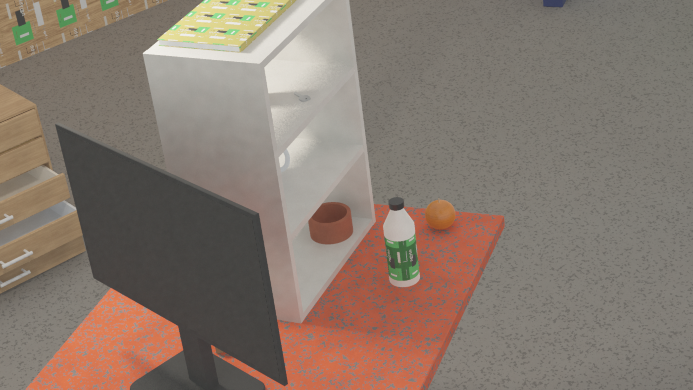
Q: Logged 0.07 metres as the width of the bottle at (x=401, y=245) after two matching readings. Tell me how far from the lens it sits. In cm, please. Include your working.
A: Physical span ≈ 7.0 cm (from the question)
Edge pixels: (385, 243), (416, 240)
Apparent span = √((416 - 385)² + (243 - 240)²) = 31 px
Focal length ≈ 1380 px
Distance from the camera = focal length × physical span / apparent span = 1380 × 7.0 / 31 = 311.6 cm
